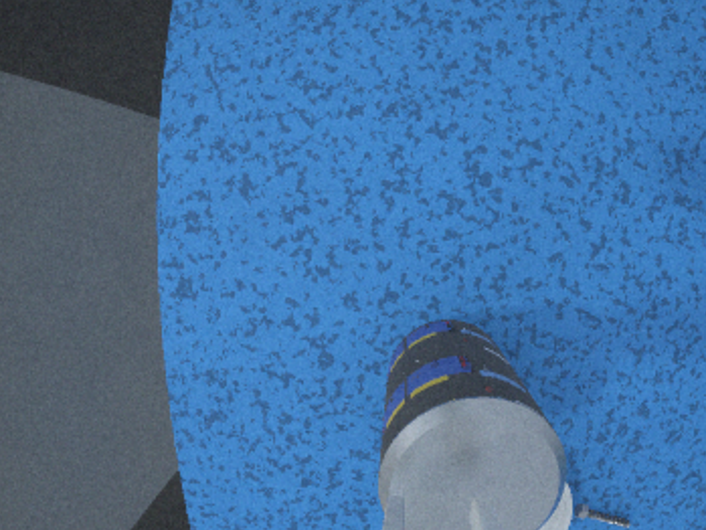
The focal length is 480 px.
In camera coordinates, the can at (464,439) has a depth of 0.14m.
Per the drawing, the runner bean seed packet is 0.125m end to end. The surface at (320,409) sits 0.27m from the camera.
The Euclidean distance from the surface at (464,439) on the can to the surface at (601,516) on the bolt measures 0.201m.
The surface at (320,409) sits 0.27m from the camera.
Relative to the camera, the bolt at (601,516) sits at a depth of 0.253m.
